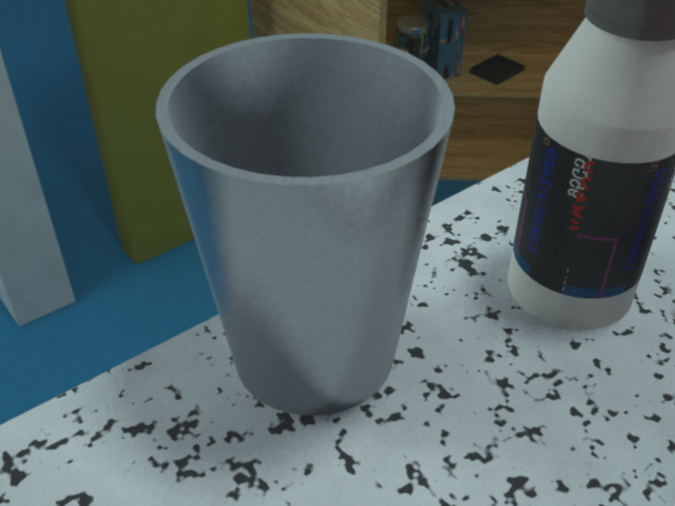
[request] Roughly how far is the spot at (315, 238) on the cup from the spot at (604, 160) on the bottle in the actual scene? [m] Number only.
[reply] 0.095
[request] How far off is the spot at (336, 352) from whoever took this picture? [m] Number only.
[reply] 0.223
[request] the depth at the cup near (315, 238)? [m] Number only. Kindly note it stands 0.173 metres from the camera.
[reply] 0.173
